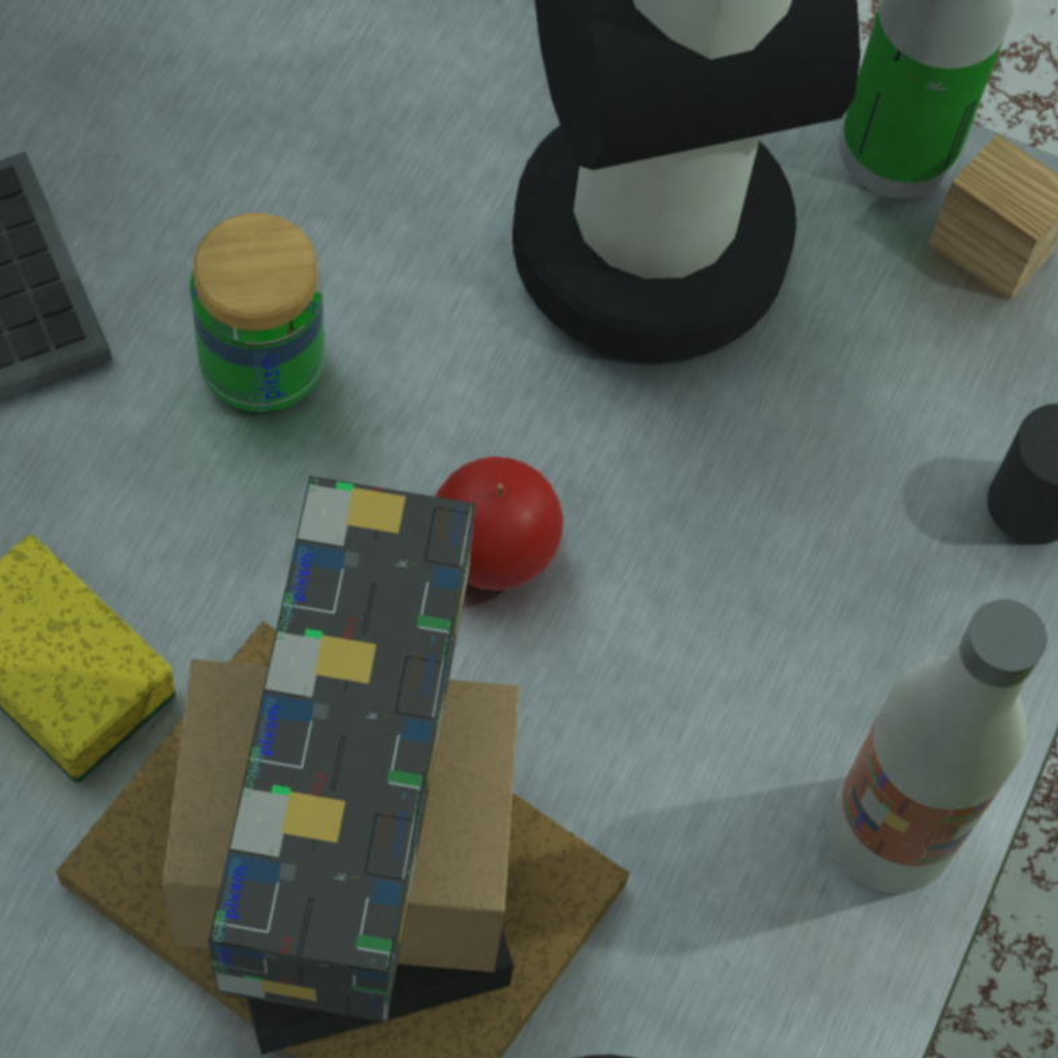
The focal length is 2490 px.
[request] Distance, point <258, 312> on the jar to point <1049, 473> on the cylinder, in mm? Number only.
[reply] 380
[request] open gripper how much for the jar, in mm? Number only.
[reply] 61
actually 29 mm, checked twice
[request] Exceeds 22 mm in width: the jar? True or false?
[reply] True
